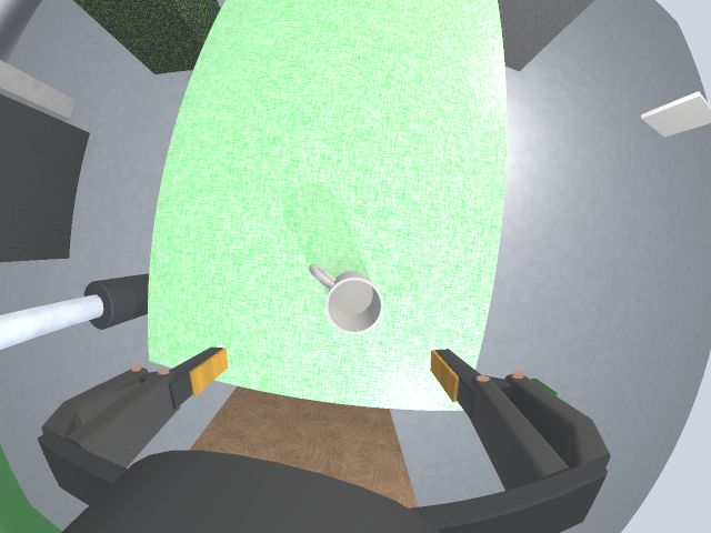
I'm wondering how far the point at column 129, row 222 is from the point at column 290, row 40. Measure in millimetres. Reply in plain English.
Straight-line distance, the point at column 290, row 40 to the point at column 129, row 222: 1435 mm.
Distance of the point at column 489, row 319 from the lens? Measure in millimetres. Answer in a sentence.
In camera coordinates, the point at column 489, row 319 has a depth of 1378 mm.
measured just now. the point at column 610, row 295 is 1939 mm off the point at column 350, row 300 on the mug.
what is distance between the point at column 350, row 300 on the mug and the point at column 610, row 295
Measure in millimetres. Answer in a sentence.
Measured point to point, the point at column 350, row 300 on the mug and the point at column 610, row 295 are 1939 mm apart.
